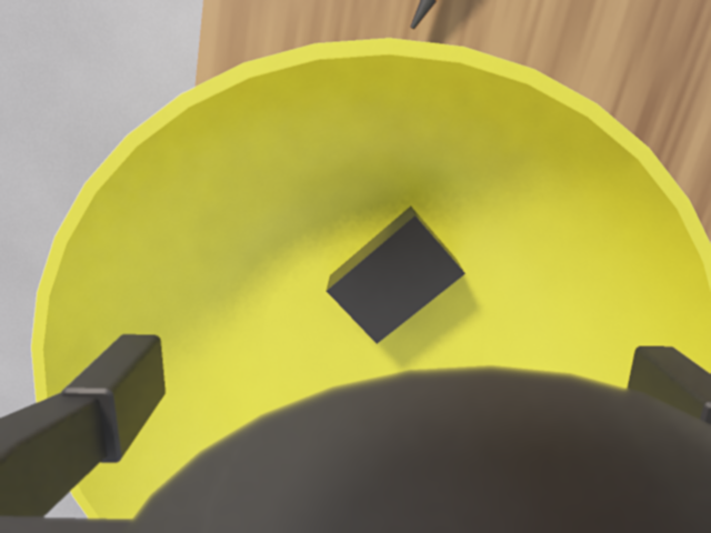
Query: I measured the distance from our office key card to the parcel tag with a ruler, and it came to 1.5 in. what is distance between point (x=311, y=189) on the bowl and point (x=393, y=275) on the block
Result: 1.4 in
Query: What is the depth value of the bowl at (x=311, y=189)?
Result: 5.7 in
